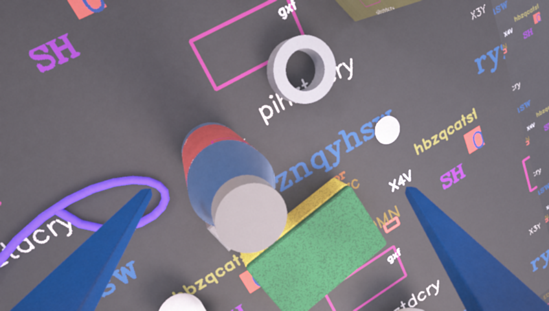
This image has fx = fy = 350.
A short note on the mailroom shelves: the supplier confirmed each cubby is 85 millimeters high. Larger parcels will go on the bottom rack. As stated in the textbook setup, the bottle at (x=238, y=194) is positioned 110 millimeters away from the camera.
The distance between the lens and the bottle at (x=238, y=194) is 110 millimeters.
